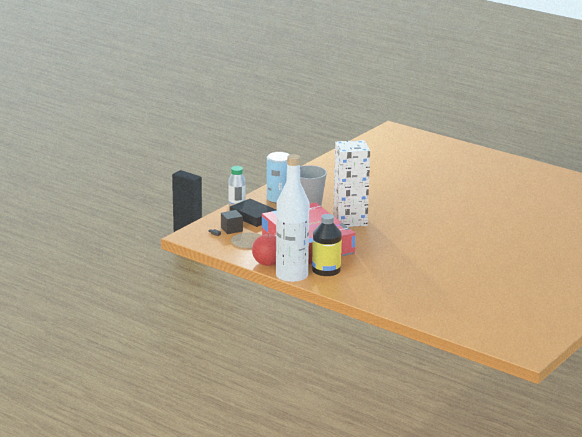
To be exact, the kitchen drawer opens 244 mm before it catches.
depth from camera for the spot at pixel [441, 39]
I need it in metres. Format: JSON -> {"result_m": 7.62}
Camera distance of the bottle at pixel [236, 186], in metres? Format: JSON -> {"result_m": 3.79}
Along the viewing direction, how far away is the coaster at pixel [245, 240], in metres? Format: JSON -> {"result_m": 3.64}
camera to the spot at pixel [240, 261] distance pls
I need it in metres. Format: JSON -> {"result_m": 3.54}
